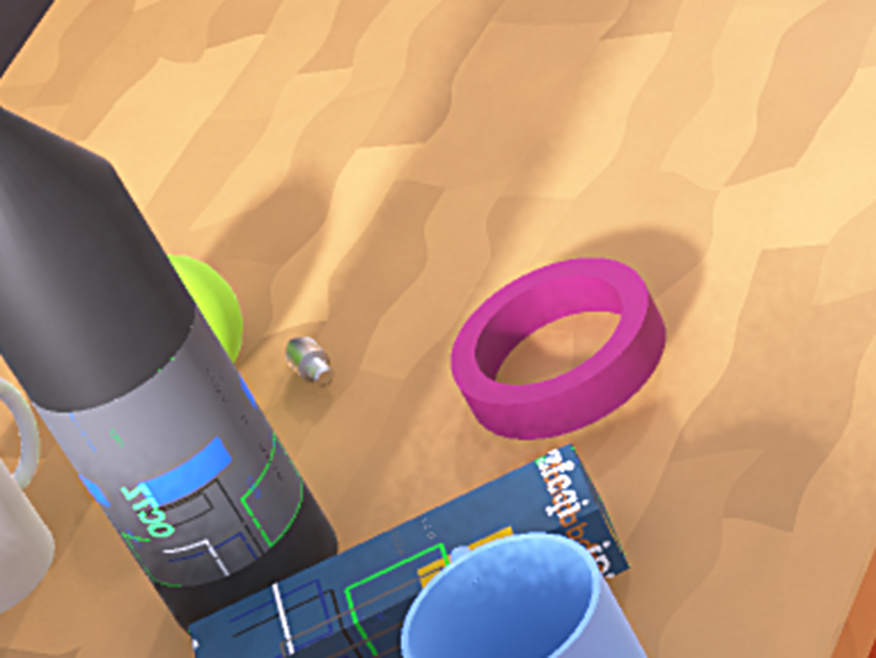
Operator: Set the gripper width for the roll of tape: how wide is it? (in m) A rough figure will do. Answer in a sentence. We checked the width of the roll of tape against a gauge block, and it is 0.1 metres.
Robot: The width across the roll of tape works out to 0.1 metres.
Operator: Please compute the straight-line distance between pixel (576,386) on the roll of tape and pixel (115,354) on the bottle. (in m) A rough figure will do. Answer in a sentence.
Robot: The distance from pixel (576,386) on the roll of tape to pixel (115,354) on the bottle is 0.2 metres.
